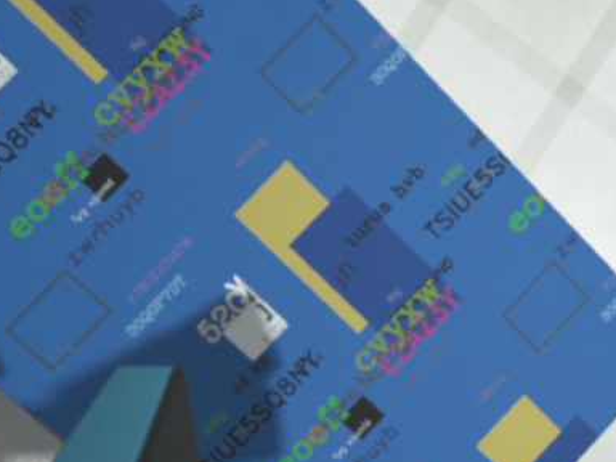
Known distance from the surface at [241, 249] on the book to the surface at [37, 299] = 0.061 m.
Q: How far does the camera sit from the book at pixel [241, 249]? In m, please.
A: 0.199 m
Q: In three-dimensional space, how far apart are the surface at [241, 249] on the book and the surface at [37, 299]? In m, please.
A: 0.061 m
